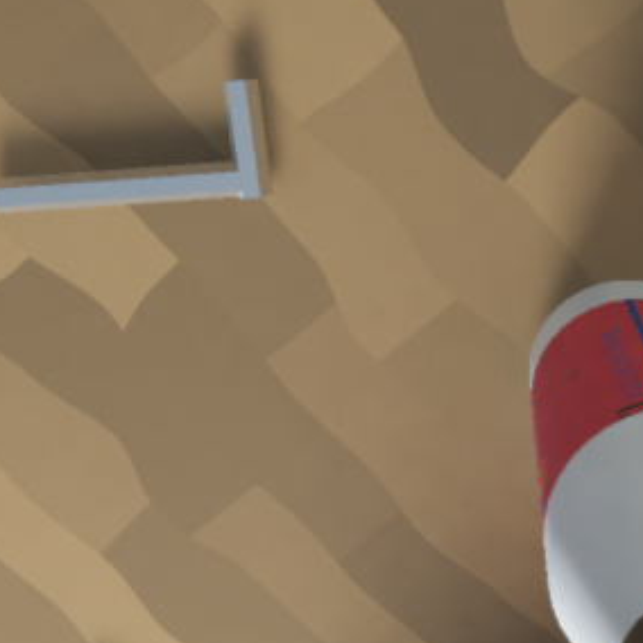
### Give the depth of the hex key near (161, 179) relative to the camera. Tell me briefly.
It's 0.207 m away.

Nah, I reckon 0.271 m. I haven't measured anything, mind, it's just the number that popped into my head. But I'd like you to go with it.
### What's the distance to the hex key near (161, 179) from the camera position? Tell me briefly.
The hex key near (161, 179) sits about 0.207 m away.

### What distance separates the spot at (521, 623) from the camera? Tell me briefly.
It's about 0.233 m away.

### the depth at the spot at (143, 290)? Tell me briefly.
Close to 0.223 m.

